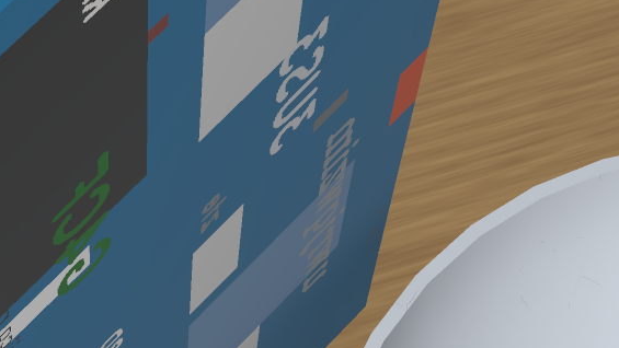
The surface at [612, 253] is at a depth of 52.6 centimeters.
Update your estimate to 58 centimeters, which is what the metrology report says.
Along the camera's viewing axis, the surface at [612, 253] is 58 centimeters out.
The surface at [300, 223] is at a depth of 49.1 centimeters.
